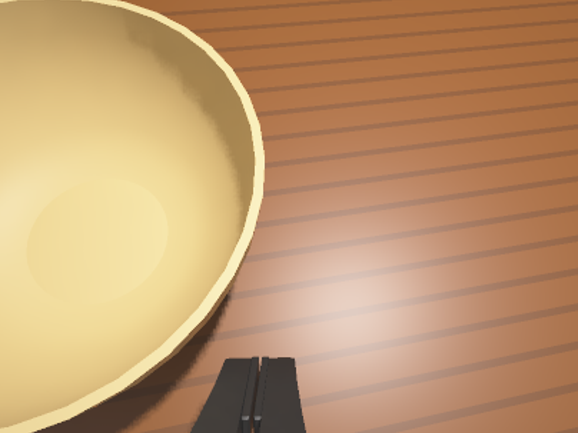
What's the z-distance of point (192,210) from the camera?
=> The depth is 18 centimeters.
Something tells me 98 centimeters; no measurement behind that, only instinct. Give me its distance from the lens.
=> Estimated at 18 centimeters.
